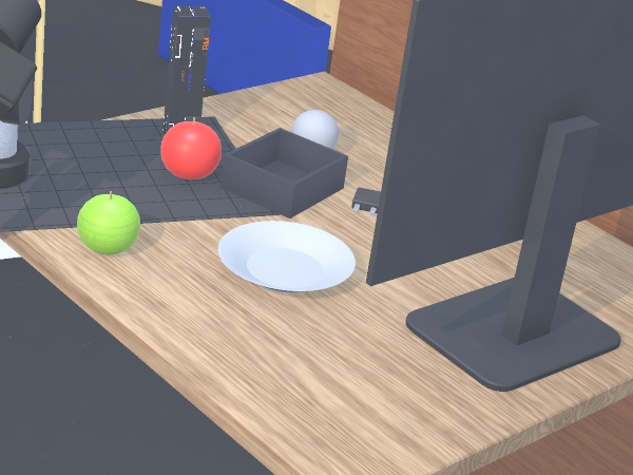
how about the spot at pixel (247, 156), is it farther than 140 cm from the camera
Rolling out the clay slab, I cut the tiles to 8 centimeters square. Yes
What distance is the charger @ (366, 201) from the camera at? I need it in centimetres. 193 cm or so.
